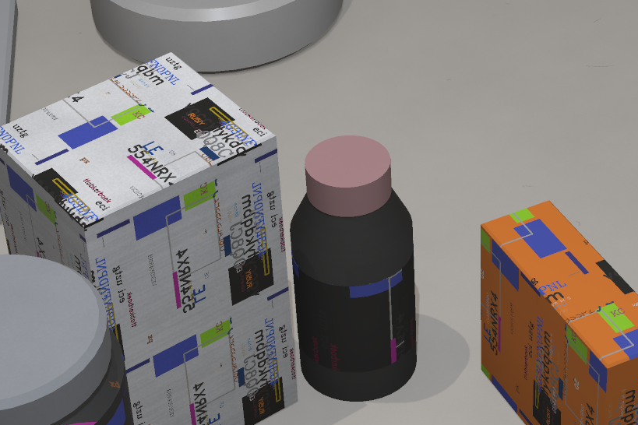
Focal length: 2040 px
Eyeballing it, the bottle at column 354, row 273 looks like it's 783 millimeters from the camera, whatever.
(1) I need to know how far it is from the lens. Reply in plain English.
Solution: Somewhere near 714 millimeters.
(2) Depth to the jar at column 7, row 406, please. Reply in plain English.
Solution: 553 millimeters, roughly.
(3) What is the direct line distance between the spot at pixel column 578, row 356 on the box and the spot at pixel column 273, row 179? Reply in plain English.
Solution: 118 millimeters or so.
